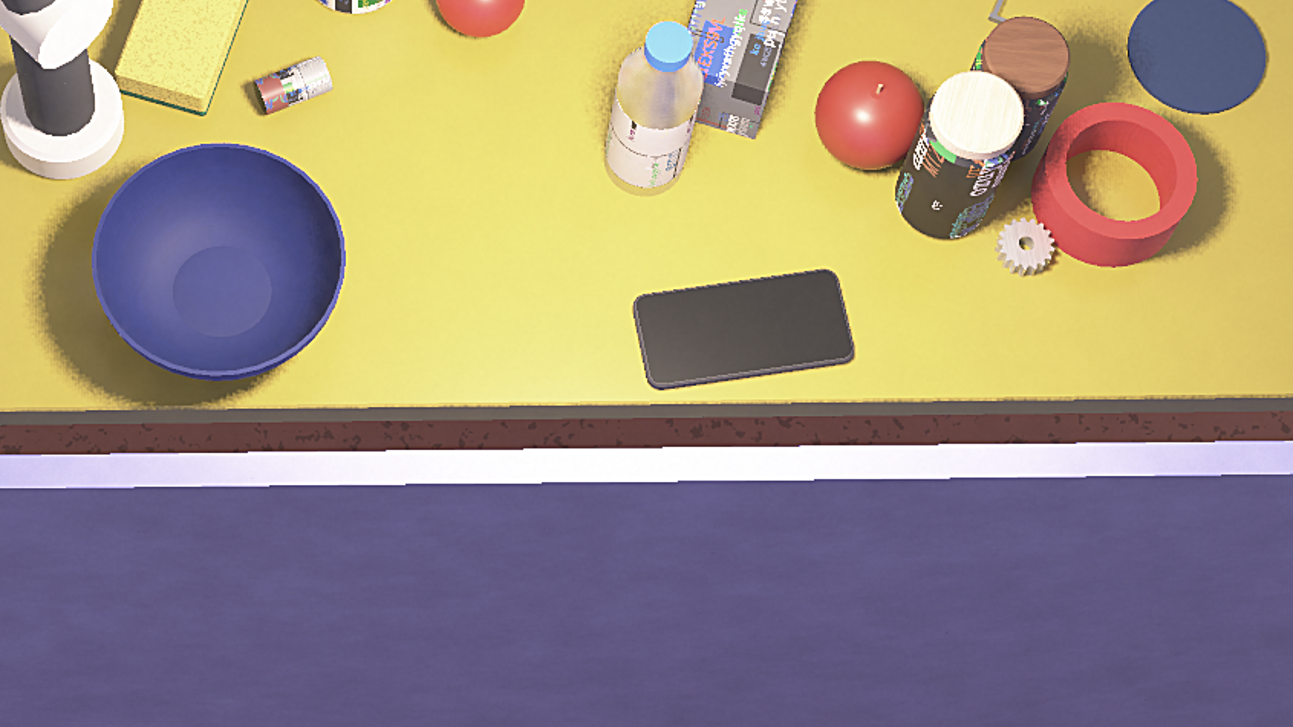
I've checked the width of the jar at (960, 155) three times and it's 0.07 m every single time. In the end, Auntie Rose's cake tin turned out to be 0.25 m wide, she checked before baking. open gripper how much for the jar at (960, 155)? 0.07 m
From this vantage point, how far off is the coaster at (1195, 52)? 2.4 m
